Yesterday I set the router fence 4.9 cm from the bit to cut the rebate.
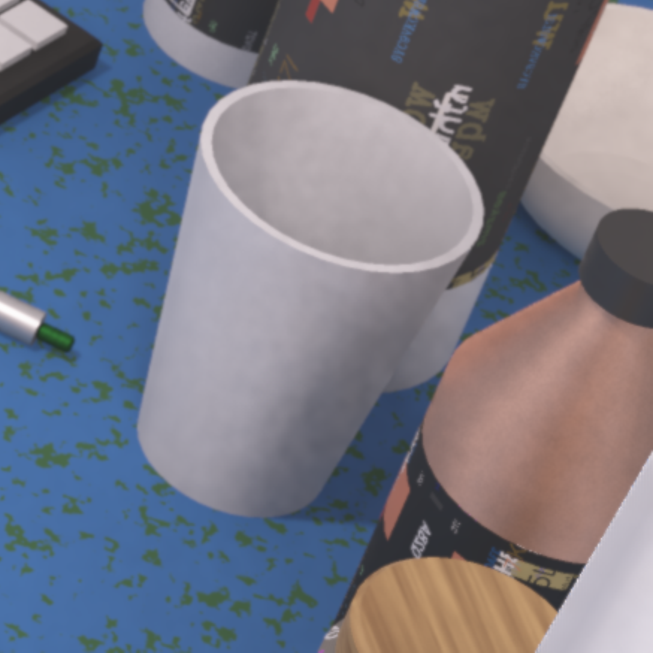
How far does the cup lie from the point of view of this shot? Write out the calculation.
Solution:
Physical size: about 7.1 cm
Endpoints: (171, 275), (419, 330)
Apparent size = sqrt((419 - 171)^2 + (330 - 275)^2) = 254 px
Focal length: about 4090 px
Distance from the camera = focal length * physical size / apparent size = 4090 * 7.1 / 254 = 114.3 cm
